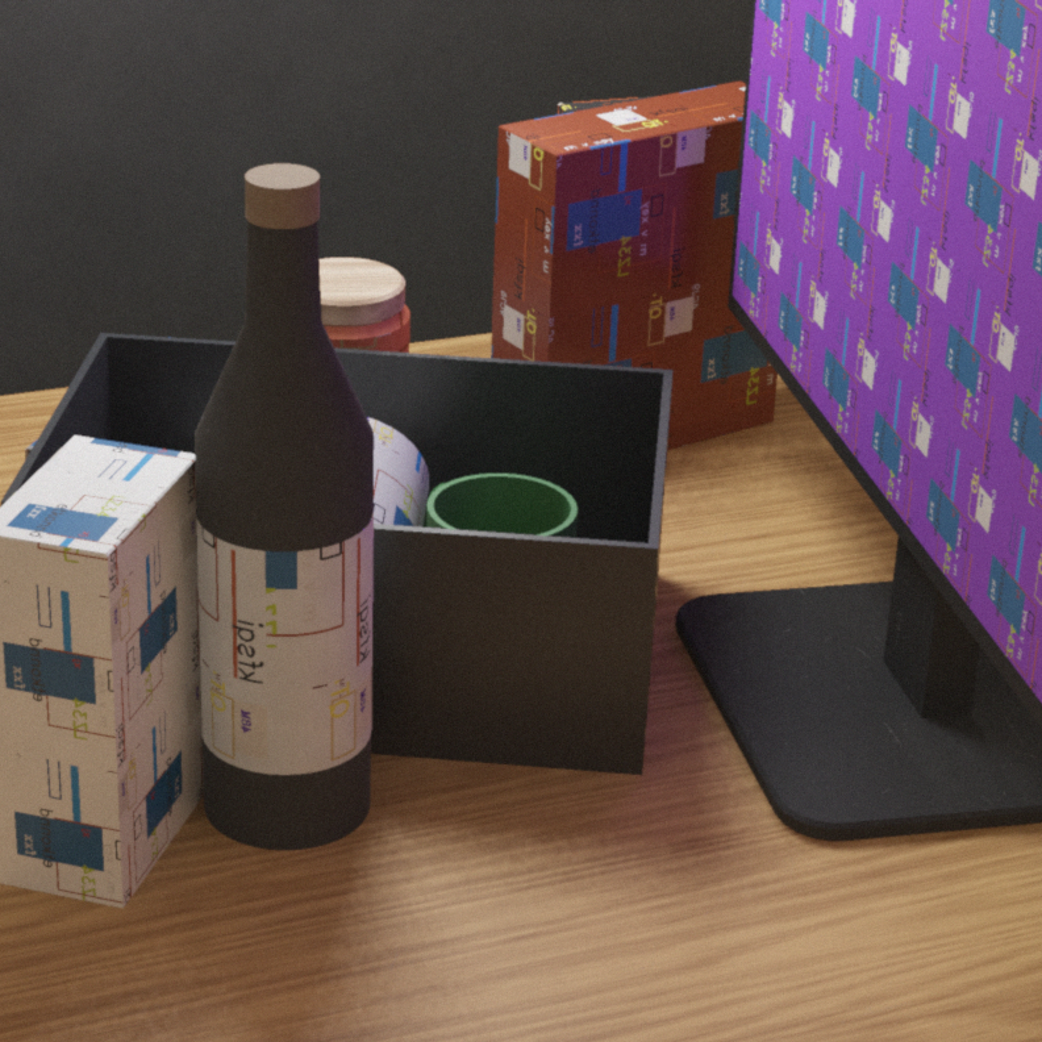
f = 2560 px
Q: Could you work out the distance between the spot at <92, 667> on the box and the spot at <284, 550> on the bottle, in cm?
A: Approximately 9.4 centimetres
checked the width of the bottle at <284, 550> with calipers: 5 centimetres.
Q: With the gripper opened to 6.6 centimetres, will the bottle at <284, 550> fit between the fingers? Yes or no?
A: Yes
